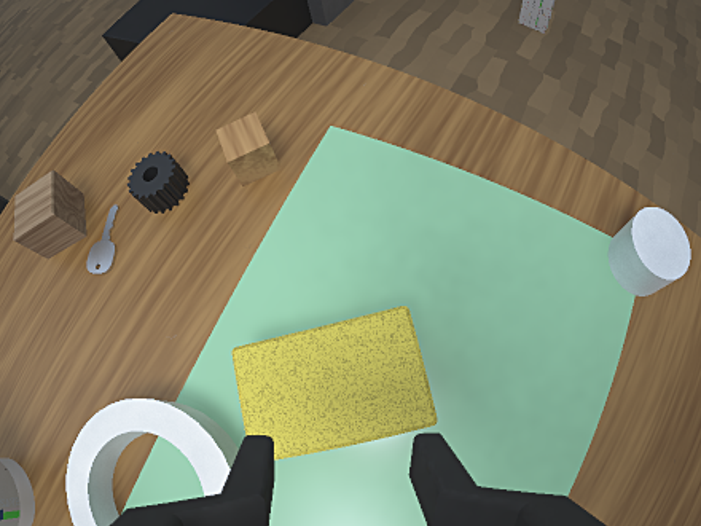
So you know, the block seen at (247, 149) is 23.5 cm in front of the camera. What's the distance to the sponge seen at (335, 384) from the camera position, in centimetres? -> 17.8 cm
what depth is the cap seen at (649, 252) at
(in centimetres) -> 18.6 cm
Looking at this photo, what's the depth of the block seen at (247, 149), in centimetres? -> 23.5 cm
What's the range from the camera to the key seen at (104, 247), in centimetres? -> 25.2 cm
